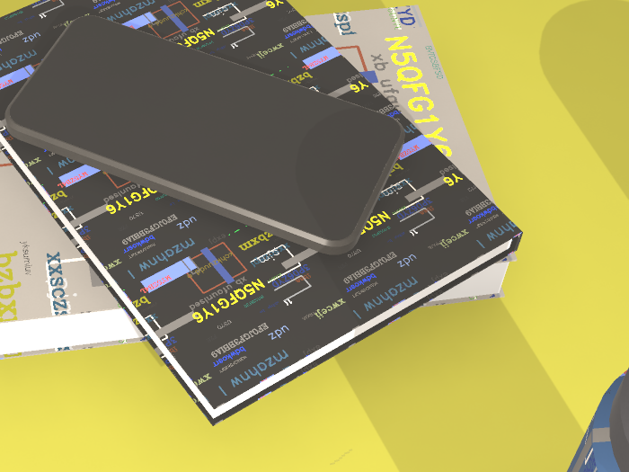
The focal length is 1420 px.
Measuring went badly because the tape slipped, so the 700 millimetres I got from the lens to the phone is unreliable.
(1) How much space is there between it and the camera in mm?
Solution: About 558 millimetres.
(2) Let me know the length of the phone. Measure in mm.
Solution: About 149 millimetres.
